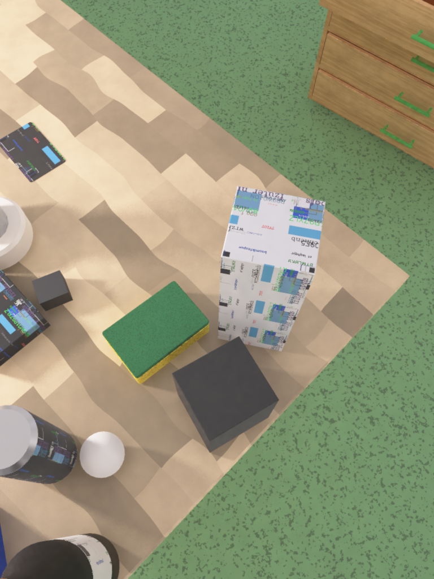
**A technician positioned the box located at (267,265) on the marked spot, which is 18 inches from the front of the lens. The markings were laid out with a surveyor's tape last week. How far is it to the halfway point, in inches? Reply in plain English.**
It works out to 9 inches.

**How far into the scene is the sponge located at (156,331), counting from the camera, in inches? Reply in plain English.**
It's 25.2 inches away.

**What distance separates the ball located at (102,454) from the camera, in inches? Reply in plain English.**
The depth is 22.3 inches.

